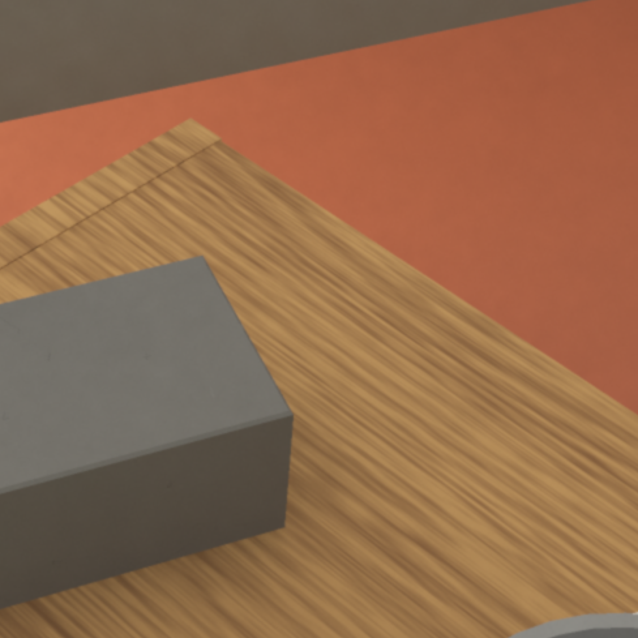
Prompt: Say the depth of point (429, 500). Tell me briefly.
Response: Approximately 431 millimetres.

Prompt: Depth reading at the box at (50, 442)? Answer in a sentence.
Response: The depth is 383 millimetres.

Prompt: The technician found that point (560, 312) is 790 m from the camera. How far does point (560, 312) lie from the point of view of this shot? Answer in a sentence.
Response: 790 m can't be right. It looks like about 788 millimetres.

